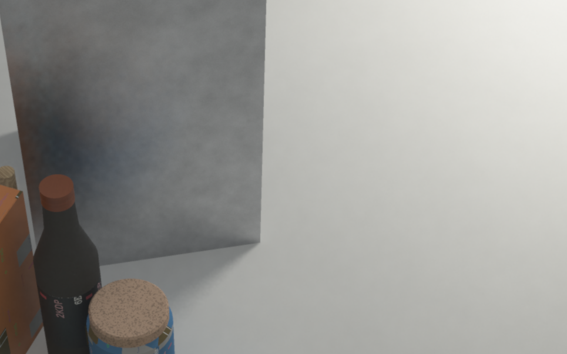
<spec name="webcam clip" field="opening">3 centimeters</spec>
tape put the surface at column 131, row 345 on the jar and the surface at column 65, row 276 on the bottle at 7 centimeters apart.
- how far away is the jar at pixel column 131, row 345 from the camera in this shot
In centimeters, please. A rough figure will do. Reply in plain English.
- 93 centimeters from the camera.
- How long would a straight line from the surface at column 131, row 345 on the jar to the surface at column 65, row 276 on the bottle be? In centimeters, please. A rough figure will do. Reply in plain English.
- Straight line: 7 centimeters.
